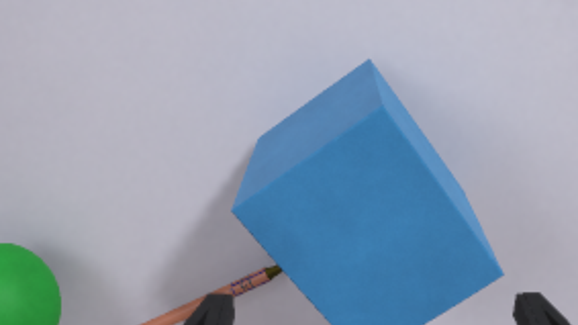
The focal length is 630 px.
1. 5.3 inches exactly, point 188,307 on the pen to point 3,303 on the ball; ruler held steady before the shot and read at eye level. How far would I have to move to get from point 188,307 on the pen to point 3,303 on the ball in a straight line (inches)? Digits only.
5.3
